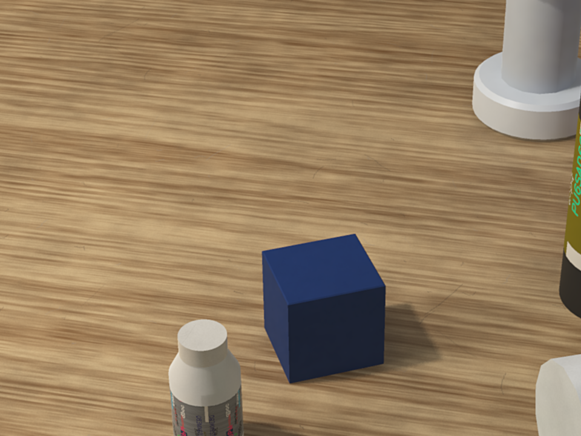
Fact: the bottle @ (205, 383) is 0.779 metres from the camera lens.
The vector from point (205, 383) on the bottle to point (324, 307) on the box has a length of 0.1 metres.
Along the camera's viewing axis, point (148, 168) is 1.069 metres out.
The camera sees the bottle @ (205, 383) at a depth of 0.779 metres.
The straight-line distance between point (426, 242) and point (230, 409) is 0.246 metres.
